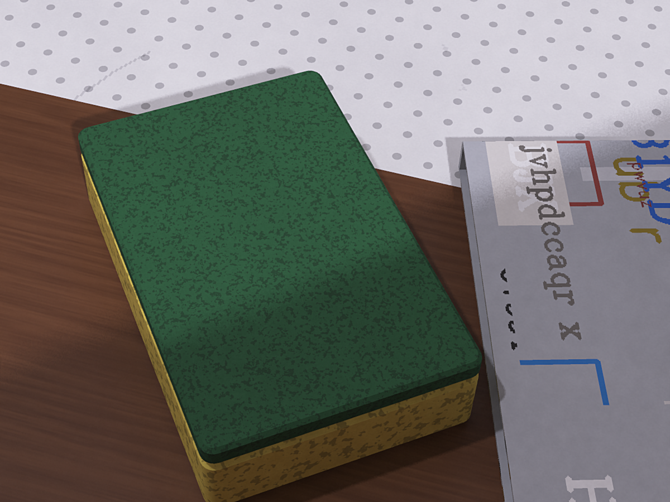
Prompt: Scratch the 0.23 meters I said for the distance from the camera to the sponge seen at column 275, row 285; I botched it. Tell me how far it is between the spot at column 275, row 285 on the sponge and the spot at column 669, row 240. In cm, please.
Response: Approximately 10.7 cm.

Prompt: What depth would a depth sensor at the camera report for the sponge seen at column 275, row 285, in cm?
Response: Maybe 30.2 cm.

